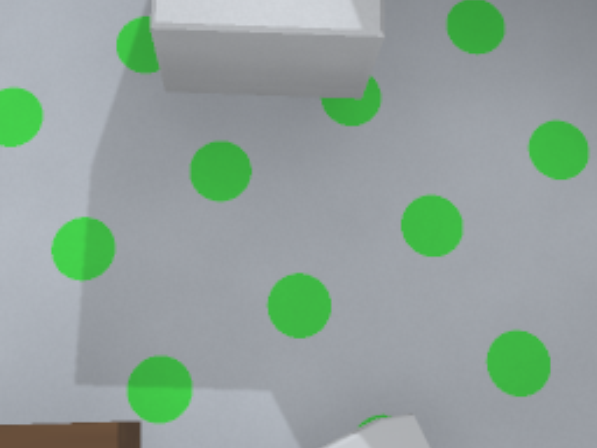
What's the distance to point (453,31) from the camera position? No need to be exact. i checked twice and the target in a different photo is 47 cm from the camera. 24 cm
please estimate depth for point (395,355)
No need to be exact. 23 cm
